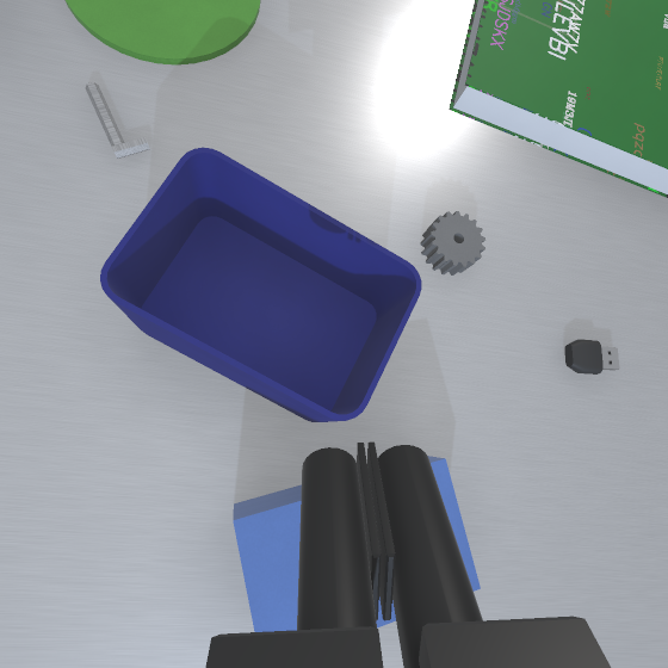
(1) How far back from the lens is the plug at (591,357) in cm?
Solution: 23.7
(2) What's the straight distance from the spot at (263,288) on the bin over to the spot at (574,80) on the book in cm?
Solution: 21.6
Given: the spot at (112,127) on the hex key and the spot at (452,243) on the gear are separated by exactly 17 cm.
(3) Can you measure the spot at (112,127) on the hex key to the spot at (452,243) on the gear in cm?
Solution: 17
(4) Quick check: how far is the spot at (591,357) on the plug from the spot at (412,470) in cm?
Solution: 18.1
